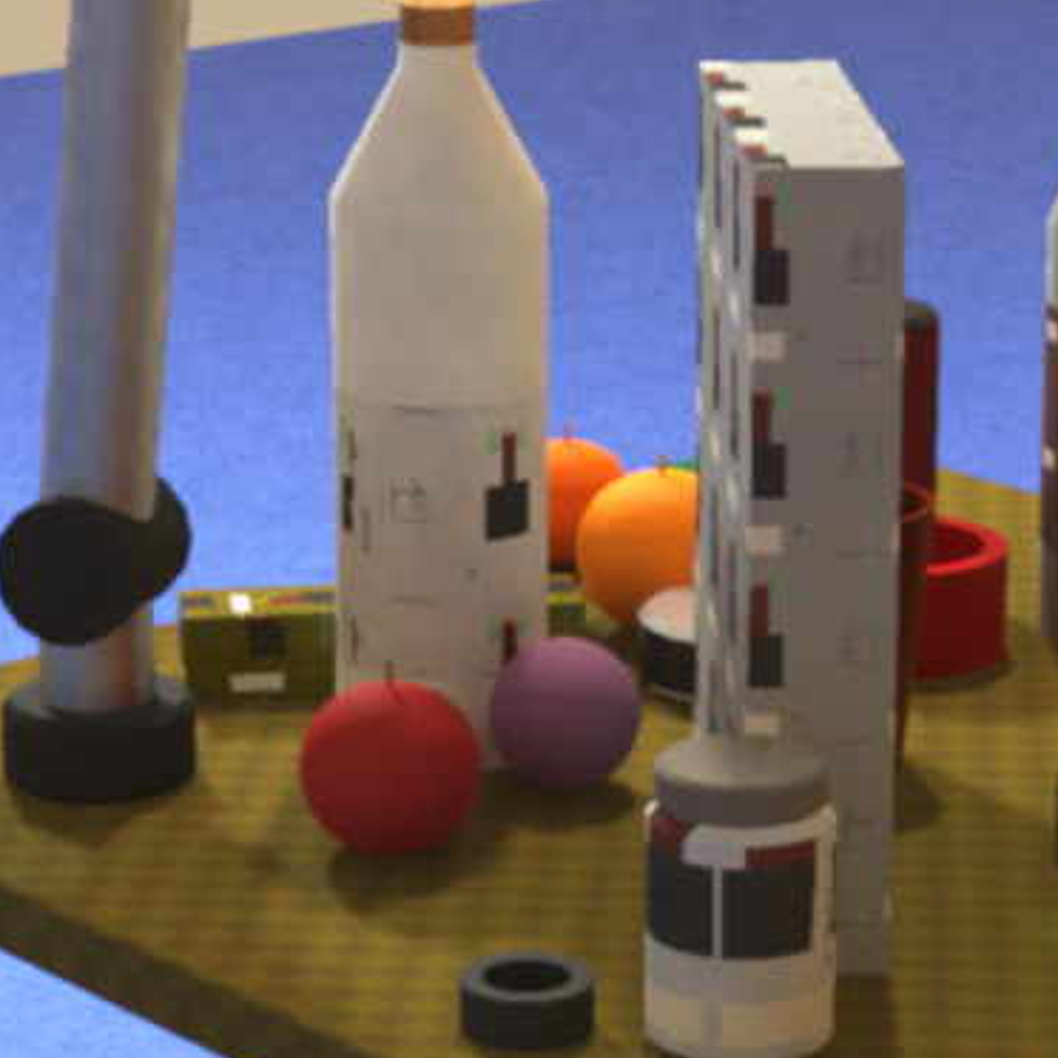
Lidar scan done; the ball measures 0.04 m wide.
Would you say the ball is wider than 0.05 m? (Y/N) N
